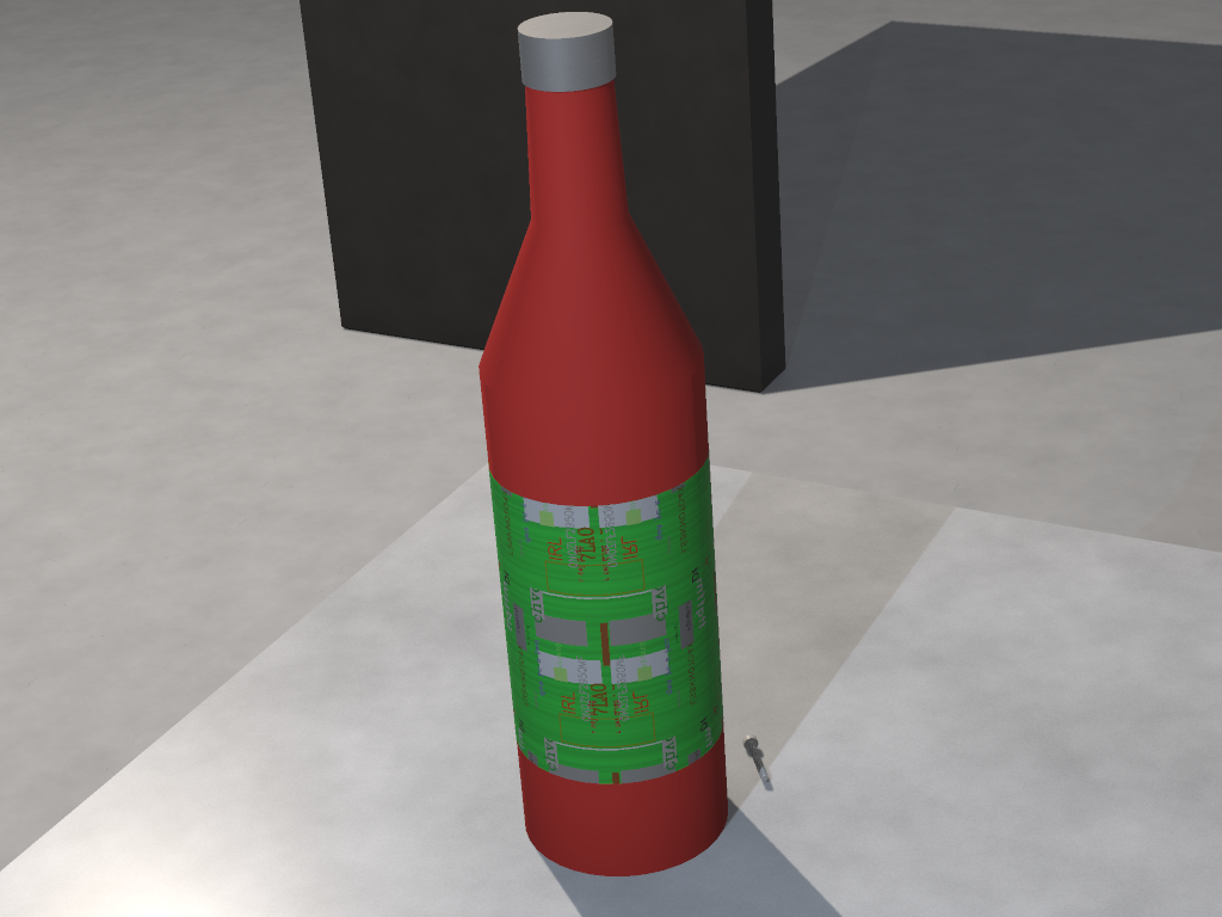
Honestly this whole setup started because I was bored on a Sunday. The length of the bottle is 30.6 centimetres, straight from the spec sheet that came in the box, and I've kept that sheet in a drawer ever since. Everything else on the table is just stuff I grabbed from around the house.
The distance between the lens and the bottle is 75.2 centimetres.
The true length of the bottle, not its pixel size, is 30.6 centimetres.
